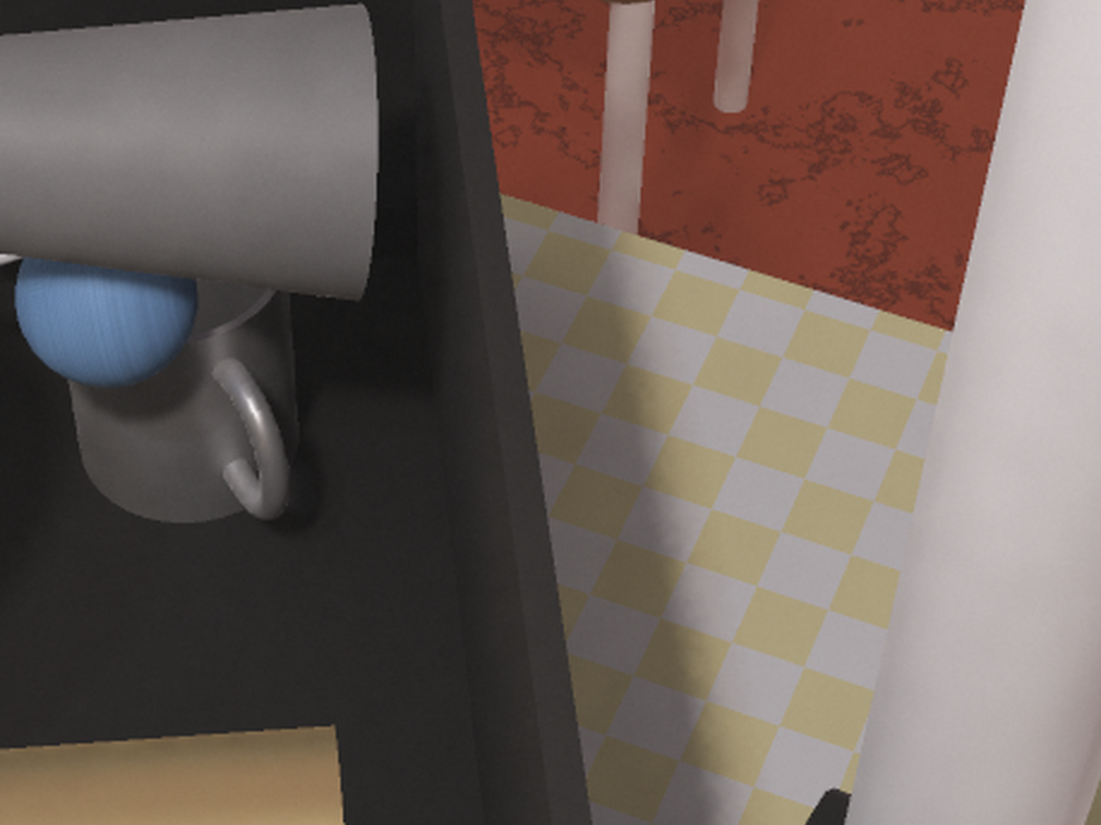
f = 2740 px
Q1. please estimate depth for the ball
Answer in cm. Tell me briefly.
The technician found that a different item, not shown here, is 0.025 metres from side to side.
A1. 83.8 centimeters or so.

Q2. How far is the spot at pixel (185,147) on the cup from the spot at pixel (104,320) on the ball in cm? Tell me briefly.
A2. 7.9 centimeters

